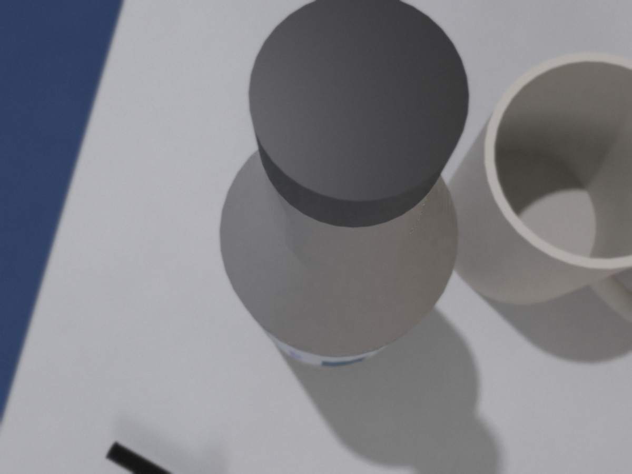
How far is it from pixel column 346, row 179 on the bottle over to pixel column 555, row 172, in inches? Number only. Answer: 10.1
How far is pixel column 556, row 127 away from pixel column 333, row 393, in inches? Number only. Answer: 5.5
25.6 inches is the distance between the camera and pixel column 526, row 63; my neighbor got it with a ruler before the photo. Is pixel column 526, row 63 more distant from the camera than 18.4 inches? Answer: yes
